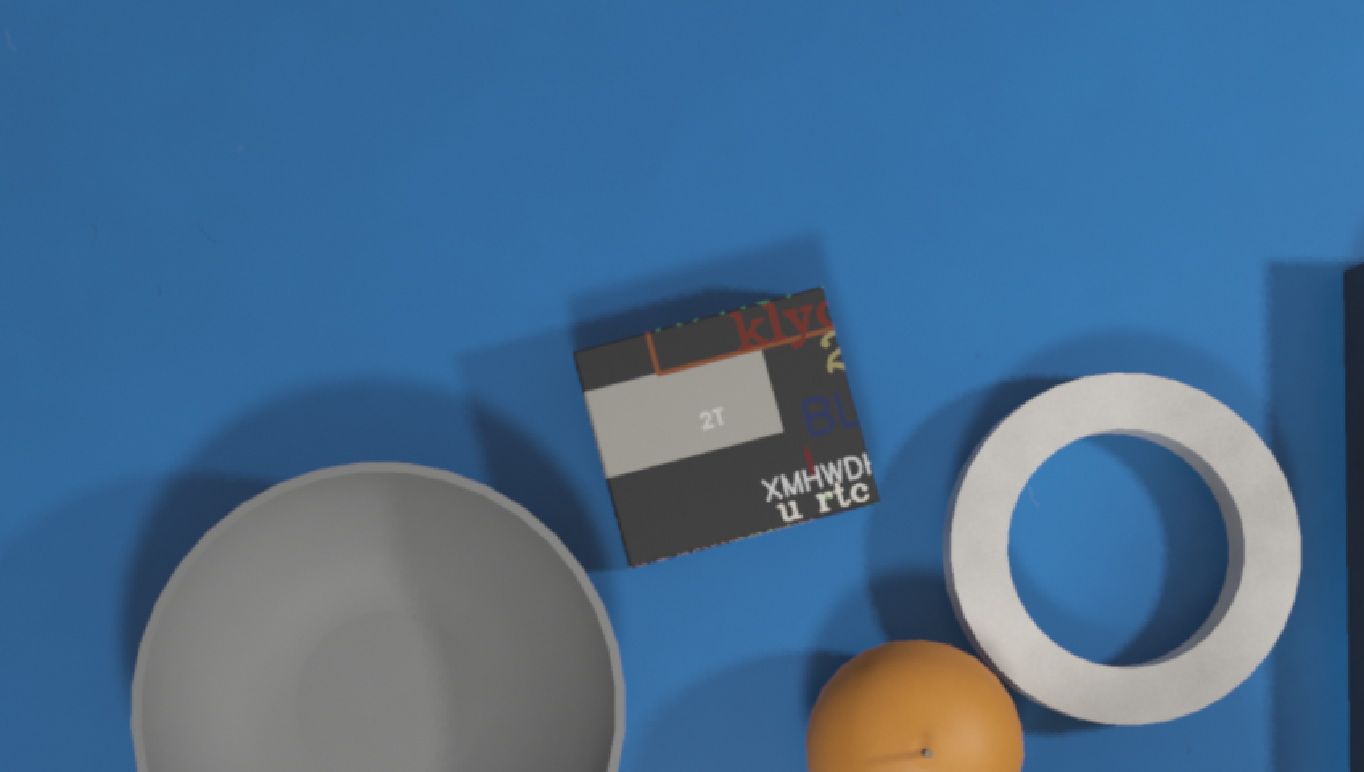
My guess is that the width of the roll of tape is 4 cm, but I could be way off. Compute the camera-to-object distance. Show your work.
Real size ≈ 11.4 cm
Edge pixels: (943, 549), (1300, 549)
Size in pixels = 1300 − 943 = 357 px
Focal length ≈ 2870 px
Depth = focal length × real size ÷ size in pixels = 2870 × 11.4 ÷ 357 = 91.6 cm
